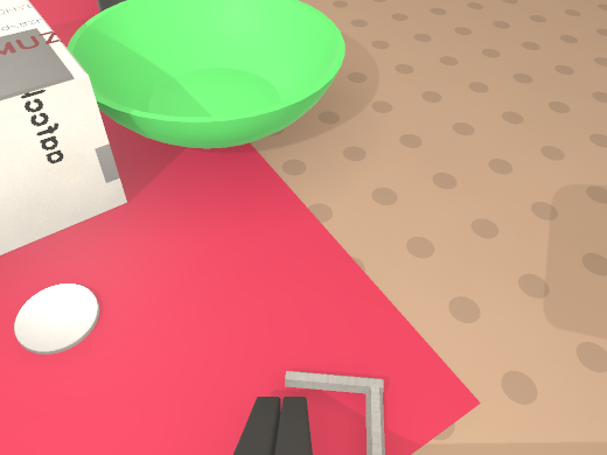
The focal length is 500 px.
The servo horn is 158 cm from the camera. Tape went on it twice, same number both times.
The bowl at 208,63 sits 26 cm from the camera.
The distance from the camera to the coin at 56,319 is 16 cm.
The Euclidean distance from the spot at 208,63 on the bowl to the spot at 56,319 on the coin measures 16 cm.
